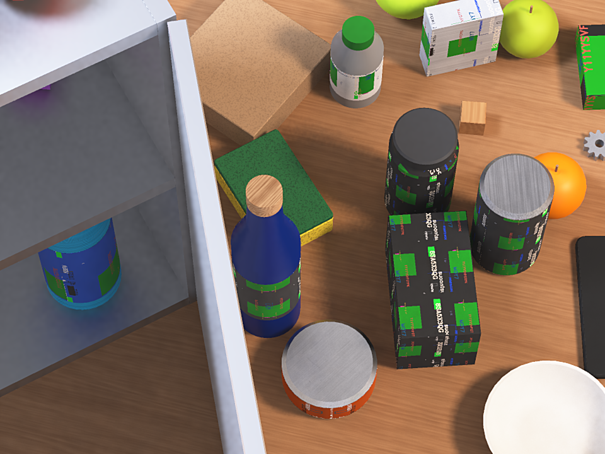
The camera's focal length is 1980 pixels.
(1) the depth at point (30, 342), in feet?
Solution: 5.8
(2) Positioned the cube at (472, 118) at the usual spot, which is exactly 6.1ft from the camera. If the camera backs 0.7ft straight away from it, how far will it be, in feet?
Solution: 6.8
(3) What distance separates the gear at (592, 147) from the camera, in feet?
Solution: 6.1
